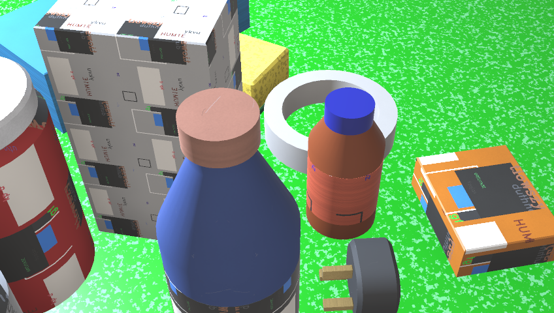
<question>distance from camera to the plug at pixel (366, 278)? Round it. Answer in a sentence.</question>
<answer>The plug at pixel (366, 278) sits 14 in from the camera.</answer>
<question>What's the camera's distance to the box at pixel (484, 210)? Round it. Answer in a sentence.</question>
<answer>The camera sees the box at pixel (484, 210) at a depth of 16 in.</answer>
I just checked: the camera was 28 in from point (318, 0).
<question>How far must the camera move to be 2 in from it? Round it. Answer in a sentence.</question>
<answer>That would be 26 in.</answer>
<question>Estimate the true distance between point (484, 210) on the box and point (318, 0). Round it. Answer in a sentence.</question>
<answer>A straight line from point (484, 210) on the box to point (318, 0) would be 14 in long.</answer>
